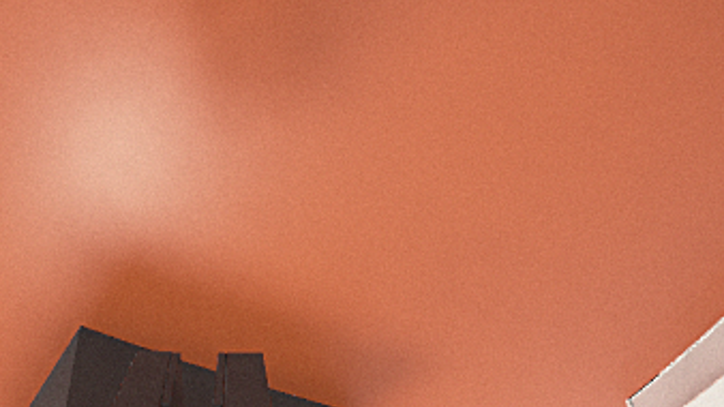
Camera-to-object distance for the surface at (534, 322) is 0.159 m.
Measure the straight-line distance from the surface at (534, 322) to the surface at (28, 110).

roughly 0.139 m

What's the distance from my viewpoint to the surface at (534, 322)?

0.159 m

